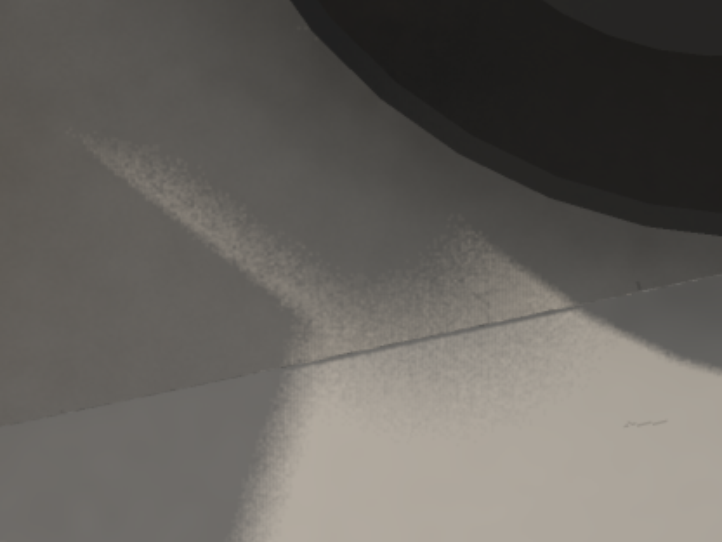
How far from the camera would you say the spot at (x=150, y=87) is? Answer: 14.2 inches.
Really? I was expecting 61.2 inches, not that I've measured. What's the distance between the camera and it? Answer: 14.2 inches.
